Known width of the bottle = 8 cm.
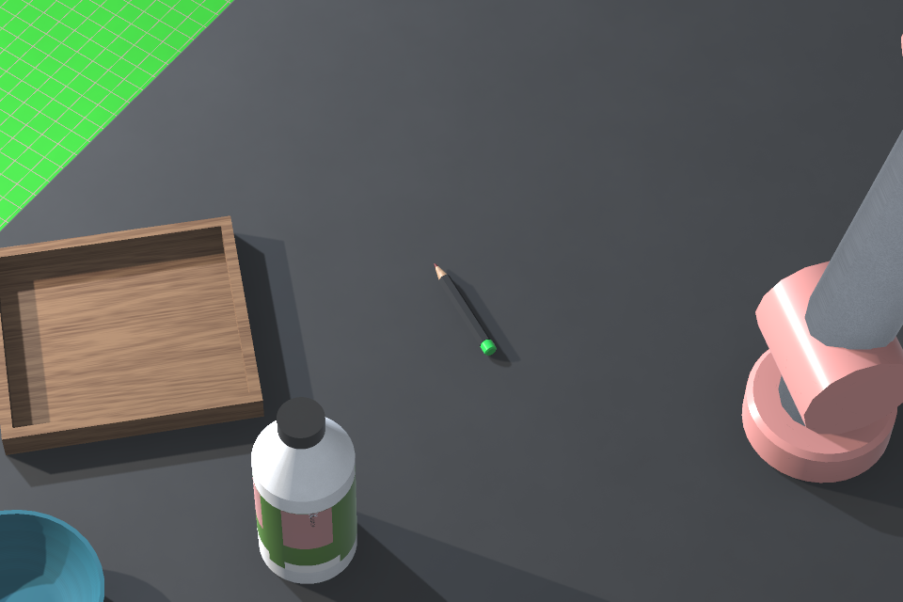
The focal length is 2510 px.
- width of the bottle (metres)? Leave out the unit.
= 0.08
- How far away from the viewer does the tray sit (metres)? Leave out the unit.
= 2.22
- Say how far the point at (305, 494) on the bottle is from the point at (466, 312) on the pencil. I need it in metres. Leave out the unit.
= 0.32
